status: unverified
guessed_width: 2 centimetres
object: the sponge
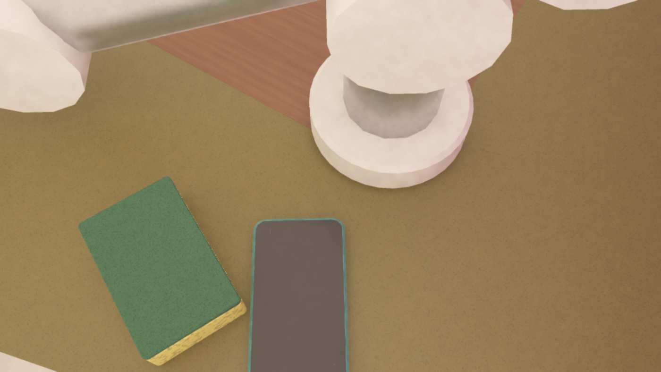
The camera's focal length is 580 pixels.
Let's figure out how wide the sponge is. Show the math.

Depth ~ 40.3 cm
Edge pixels: (113, 298), (208, 242)
Size in pixels = sqrt((208 - 113)**2 + (298 - 242)**2) = 110 px
Real size = depth * size in pixels / focal length = 40.3 * 110 / 580 = 7.6 cm
